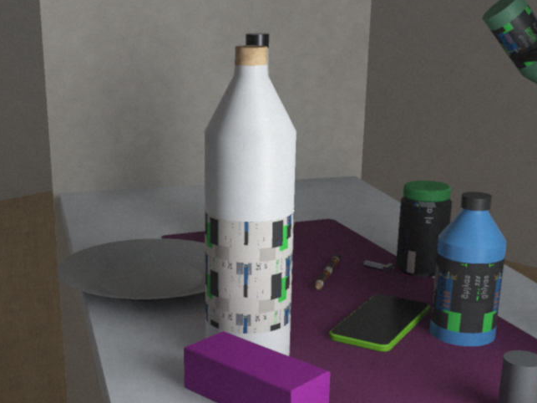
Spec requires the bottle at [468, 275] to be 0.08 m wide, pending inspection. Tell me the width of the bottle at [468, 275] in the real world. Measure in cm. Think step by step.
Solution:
Distance ≈ 89.7 cm
Opposite edges: (436, 264), (502, 272)
Apparent size = sqrt((502 - 436)^2 + (272 - 264)^2) = 66 px
Focal length ≈ 850 px
Real size = distance * apparent size / focal length = 89.7 * 66 / 850 = 7.0 cm
